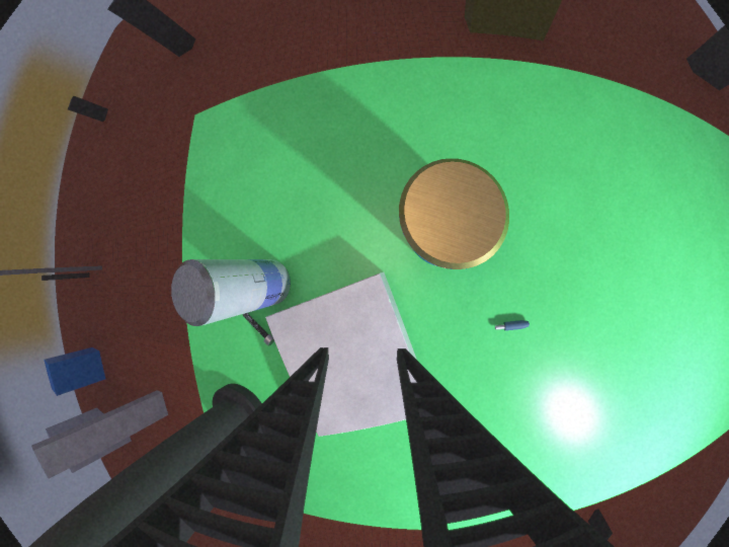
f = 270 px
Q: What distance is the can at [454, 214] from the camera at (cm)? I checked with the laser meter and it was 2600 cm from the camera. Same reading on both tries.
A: It looks closer to 16.1 cm, so I'd double-check that 2600 cm.
